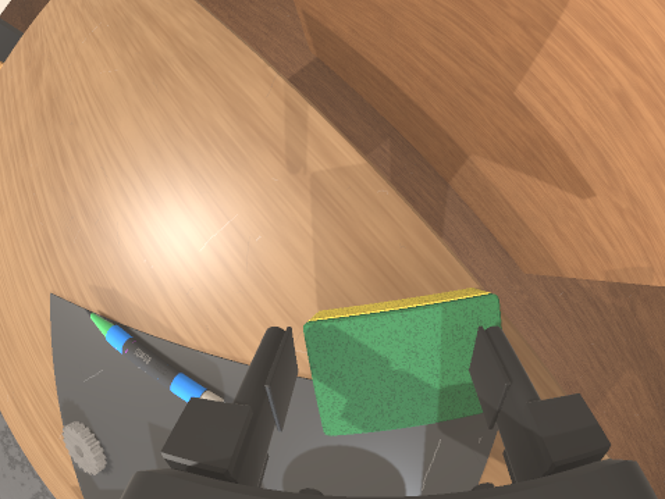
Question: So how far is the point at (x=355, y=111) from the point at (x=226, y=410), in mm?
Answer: 874 mm

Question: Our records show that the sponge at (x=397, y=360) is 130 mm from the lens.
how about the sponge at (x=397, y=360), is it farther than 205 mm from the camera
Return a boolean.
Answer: false

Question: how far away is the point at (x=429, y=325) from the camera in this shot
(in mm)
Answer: 129 mm

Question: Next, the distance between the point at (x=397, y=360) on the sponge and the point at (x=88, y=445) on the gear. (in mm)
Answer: 273 mm

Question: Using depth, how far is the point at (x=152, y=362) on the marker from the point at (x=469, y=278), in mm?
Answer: 197 mm

